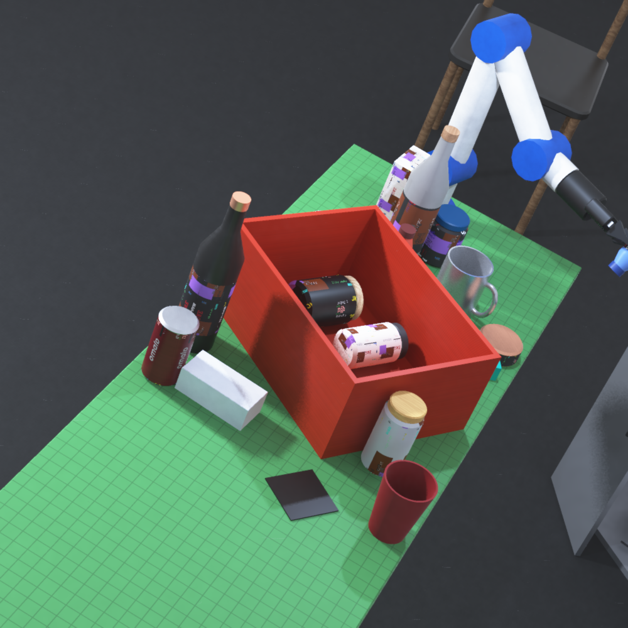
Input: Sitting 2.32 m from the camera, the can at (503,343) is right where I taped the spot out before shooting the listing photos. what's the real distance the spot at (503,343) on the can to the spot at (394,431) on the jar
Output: 0.38 m
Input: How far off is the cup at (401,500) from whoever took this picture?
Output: 1.91 m
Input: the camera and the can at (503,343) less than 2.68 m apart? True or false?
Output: true
